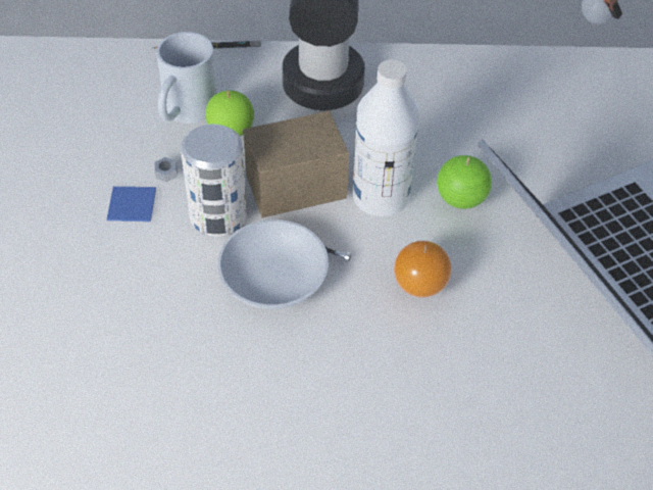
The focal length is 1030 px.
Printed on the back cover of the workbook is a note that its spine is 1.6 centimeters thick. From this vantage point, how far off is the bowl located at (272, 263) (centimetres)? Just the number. 115.2
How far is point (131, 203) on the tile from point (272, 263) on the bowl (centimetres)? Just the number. 19
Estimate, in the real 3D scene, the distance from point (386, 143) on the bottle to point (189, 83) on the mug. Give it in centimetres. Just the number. 28
